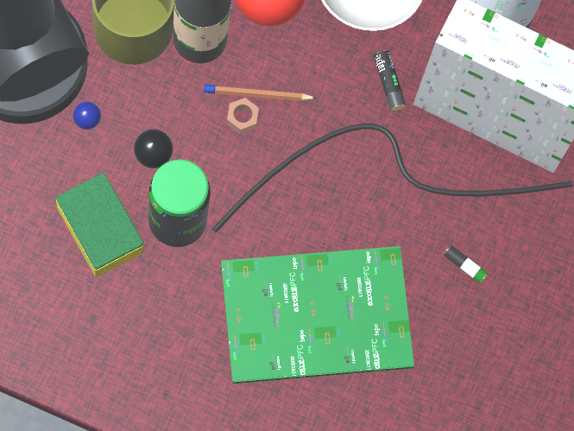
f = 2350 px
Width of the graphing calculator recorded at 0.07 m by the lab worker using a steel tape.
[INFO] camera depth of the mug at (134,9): 2.59 m
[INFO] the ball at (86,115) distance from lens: 2.53 m
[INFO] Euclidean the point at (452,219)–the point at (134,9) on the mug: 0.42 m
